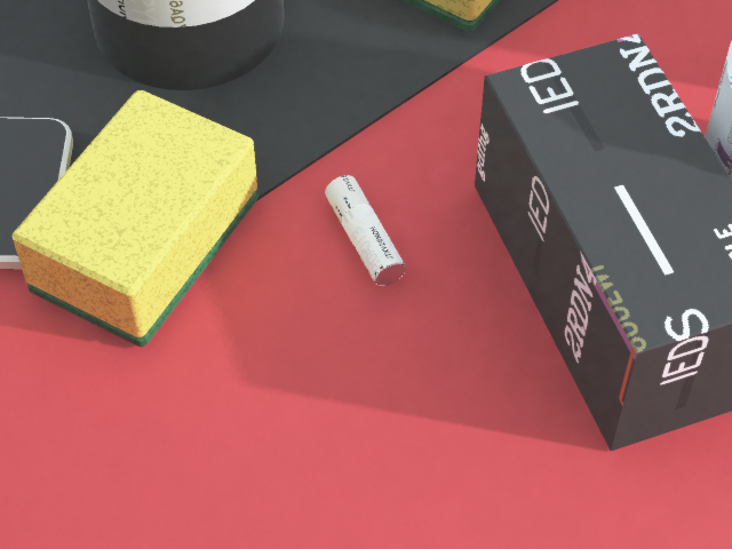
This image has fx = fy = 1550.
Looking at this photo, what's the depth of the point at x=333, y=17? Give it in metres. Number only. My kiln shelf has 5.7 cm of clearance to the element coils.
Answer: 0.716
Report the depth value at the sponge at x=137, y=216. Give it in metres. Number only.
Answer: 0.601
